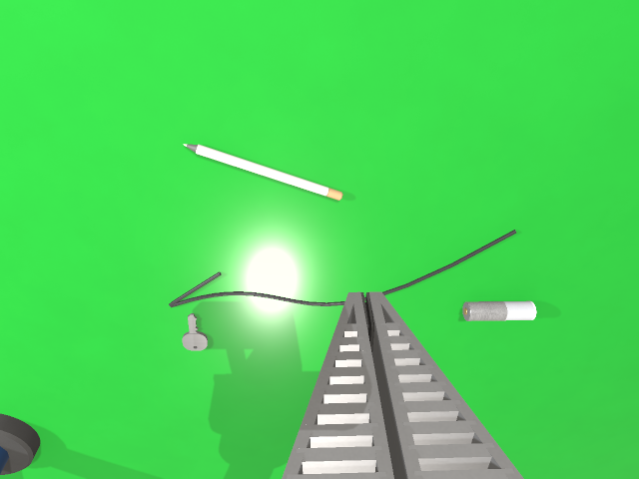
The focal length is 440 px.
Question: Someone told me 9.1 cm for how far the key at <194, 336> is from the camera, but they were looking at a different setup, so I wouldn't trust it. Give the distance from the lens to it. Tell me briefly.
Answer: 42 cm.

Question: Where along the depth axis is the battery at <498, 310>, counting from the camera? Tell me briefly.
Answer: It's about 41.1 cm away.

